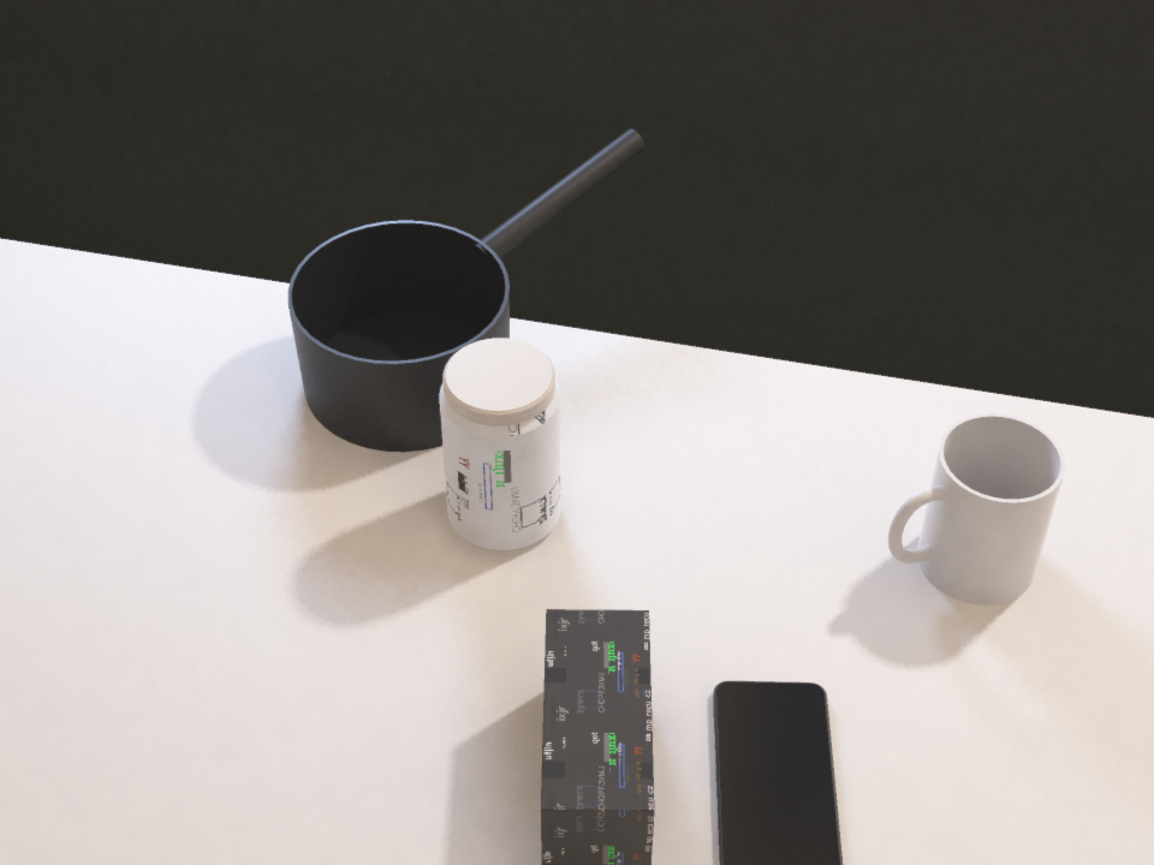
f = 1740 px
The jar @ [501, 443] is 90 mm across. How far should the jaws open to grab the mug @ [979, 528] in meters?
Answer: Roughly 0.101 metres
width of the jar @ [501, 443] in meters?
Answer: 0.09 metres
